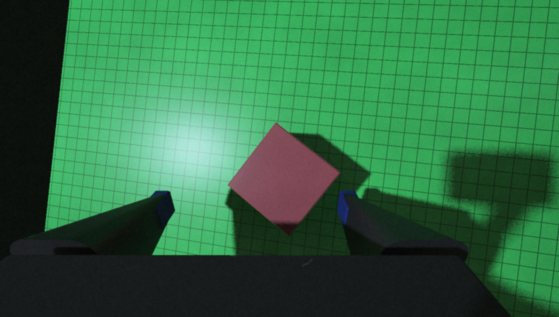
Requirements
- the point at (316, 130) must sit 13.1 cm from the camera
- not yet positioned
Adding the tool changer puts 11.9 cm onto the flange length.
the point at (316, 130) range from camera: 15.2 cm
